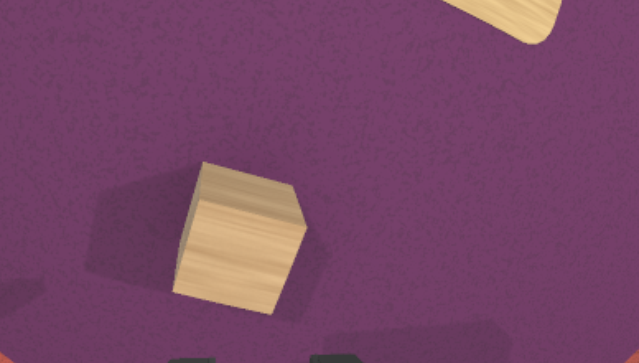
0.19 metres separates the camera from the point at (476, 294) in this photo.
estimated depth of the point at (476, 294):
0.19 metres
